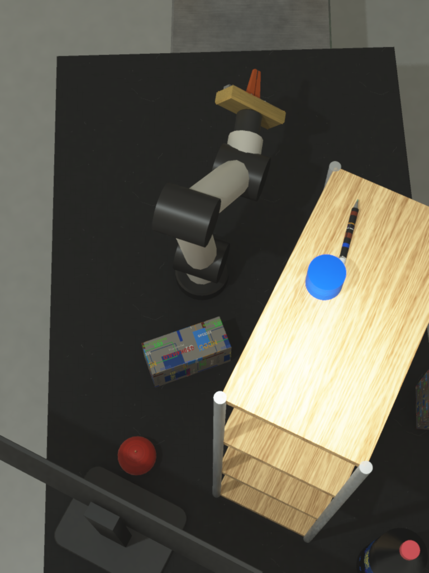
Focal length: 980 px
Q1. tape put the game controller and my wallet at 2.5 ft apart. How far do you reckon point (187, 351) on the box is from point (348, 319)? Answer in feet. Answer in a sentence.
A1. Between point (187, 351) on the box and point (348, 319), the distance is 2.3 ft.

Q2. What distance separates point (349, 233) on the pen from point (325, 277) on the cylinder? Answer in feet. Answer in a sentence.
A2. Going straight from point (349, 233) on the pen to point (325, 277) on the cylinder covers 0.3 ft.

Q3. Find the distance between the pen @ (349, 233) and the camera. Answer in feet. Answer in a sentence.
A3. The distance from the camera to the pen @ (349, 233) is 4.2 ft.

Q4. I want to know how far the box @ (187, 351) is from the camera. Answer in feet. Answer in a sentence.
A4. The camera is separated from the box @ (187, 351) by 6.3 ft.

